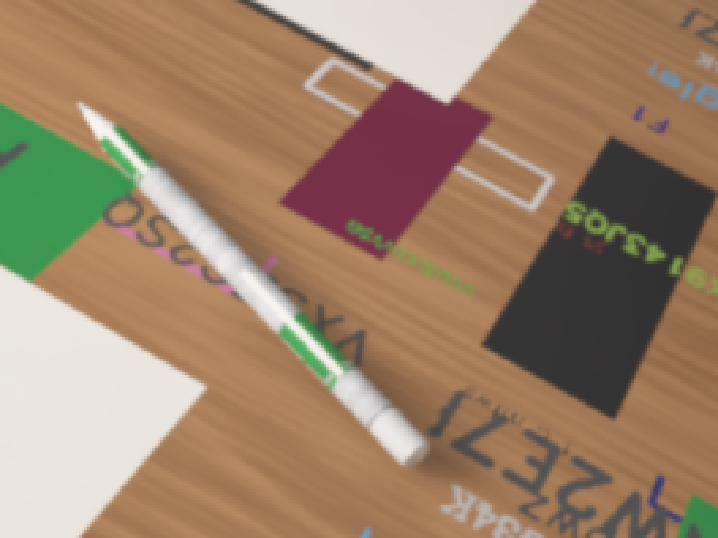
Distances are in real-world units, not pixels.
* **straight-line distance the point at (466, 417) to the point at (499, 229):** 2.4 in.
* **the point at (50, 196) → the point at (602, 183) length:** 5.8 in.
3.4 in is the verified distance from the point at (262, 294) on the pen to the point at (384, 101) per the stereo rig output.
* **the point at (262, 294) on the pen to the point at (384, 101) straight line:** 3.4 in.
